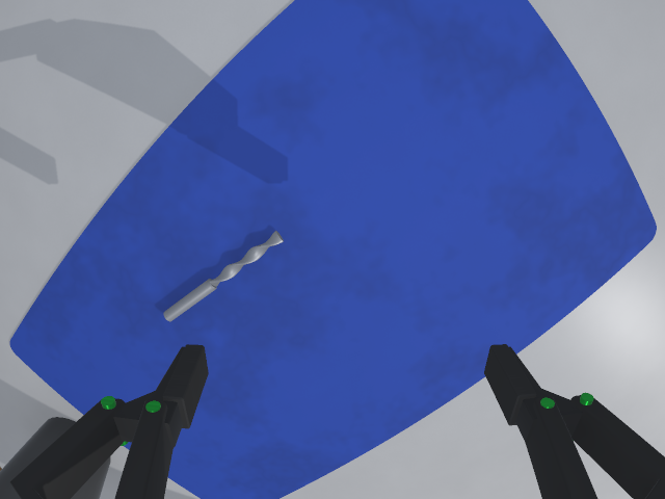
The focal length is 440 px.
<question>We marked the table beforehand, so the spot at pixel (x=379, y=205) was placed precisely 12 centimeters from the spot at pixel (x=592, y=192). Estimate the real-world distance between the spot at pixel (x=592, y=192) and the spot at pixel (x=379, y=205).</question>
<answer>12 centimeters.</answer>
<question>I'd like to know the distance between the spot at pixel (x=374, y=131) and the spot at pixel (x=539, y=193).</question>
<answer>9.3 centimeters.</answer>
